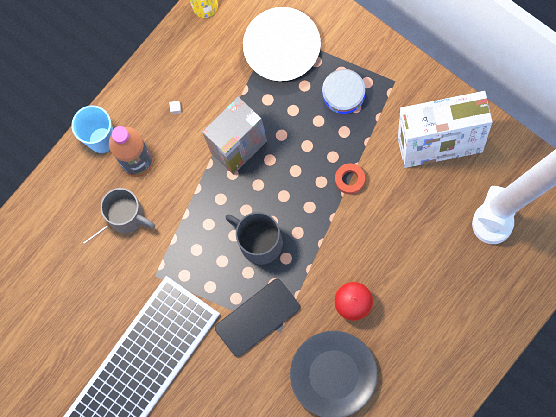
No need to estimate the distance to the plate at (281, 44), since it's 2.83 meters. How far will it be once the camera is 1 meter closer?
1.83 meters
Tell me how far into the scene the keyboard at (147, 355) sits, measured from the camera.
2.69 meters
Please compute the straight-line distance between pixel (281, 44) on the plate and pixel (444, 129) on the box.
0.45 meters
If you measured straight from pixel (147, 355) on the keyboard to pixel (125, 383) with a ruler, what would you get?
0.07 meters
